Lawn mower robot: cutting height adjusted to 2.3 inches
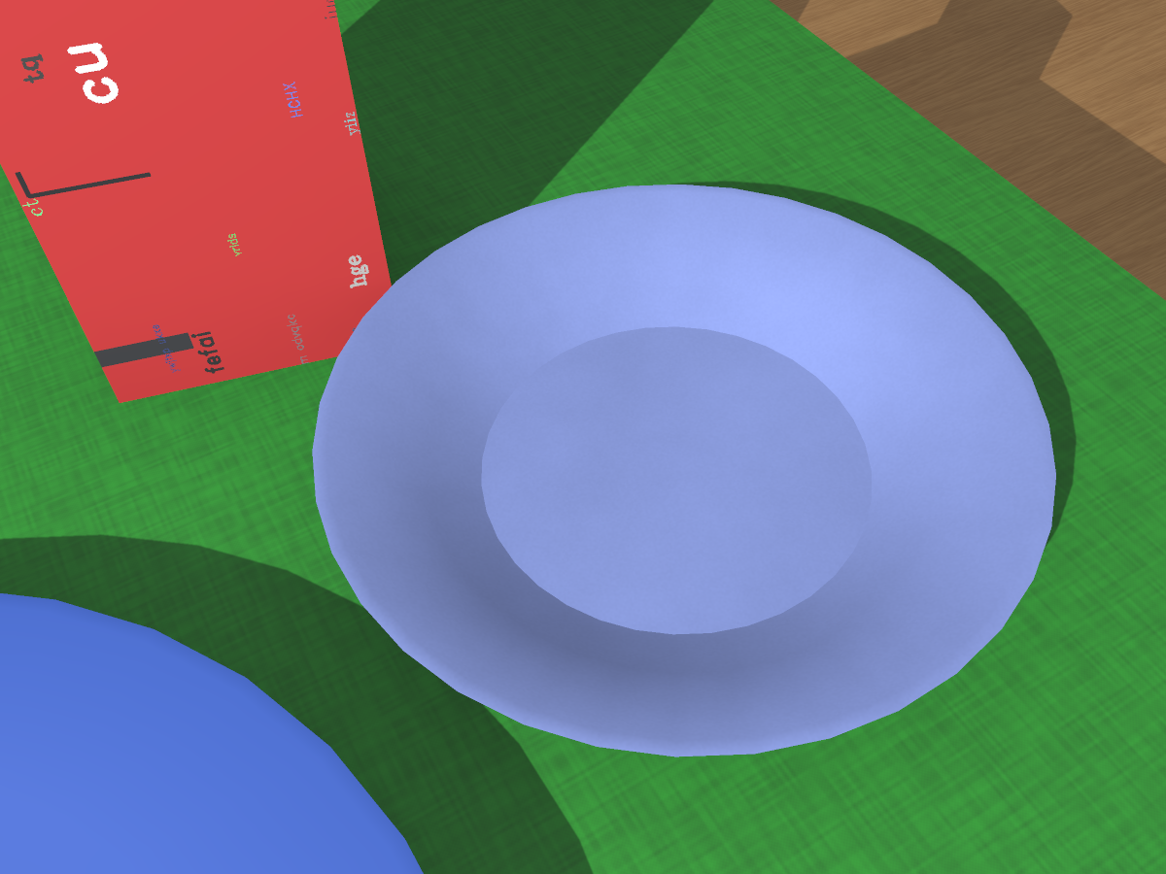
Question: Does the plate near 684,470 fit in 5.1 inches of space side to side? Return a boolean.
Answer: false

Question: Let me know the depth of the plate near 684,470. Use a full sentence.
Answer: The camera sees the plate near 684,470 at a depth of 10.6 inches.

